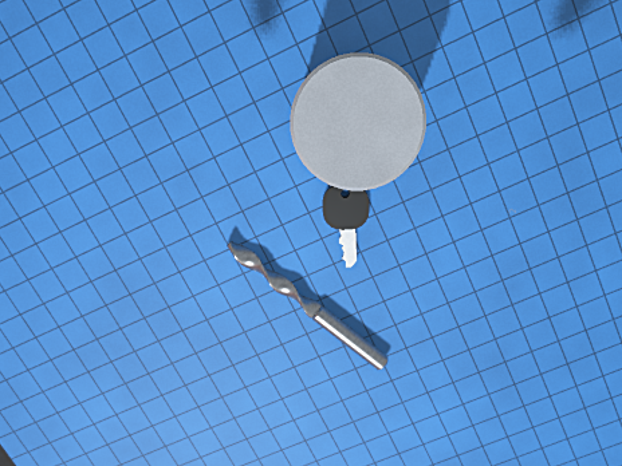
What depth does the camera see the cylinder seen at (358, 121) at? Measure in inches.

Its depth is about 8.4 in.

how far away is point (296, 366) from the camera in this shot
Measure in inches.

About 11.7 in.

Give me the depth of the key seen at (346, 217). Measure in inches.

The key seen at (346, 217) sits about 10.7 in away.

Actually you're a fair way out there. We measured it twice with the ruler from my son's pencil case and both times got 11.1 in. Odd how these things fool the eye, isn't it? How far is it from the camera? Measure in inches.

From what you told me, 11.1 in.

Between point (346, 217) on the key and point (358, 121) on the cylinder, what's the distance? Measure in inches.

Straight line: 2.8 in.

